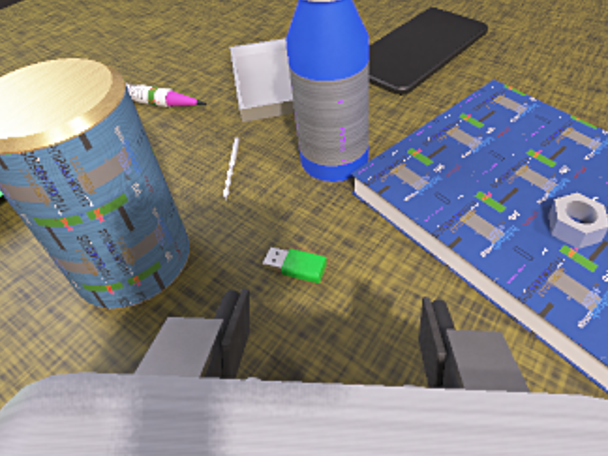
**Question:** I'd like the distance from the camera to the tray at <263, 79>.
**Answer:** 40.9 centimetres

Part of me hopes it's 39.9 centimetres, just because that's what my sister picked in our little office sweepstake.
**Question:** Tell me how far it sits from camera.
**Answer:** 40.9 centimetres

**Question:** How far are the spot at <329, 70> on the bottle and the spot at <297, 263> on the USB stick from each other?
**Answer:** 11.1 centimetres

